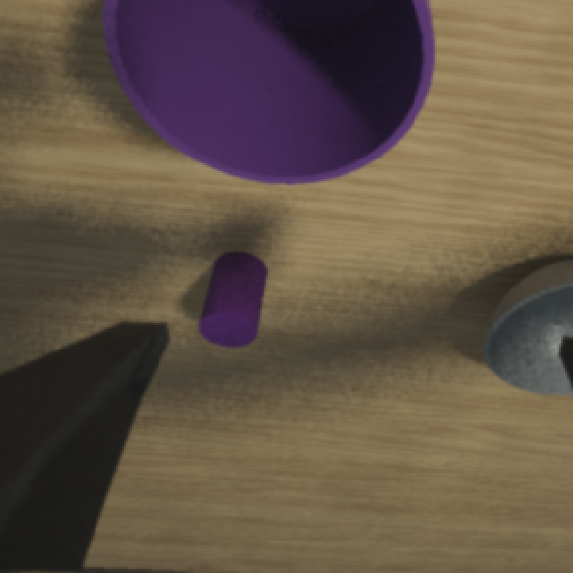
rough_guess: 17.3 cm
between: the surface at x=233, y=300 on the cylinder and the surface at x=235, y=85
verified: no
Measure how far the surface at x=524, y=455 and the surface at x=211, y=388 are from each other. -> around 27.3 cm
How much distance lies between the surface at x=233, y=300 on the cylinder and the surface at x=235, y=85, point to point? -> around 15.3 cm
